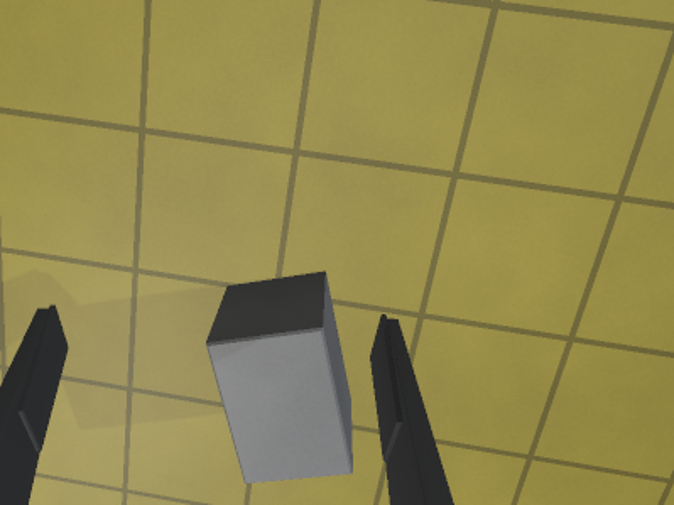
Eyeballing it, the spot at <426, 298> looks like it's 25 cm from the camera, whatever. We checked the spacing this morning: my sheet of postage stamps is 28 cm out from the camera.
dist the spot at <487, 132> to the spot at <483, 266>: 4 cm
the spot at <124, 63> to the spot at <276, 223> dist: 6 cm
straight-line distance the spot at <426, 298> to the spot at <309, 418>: 5 cm
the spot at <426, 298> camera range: 19 cm
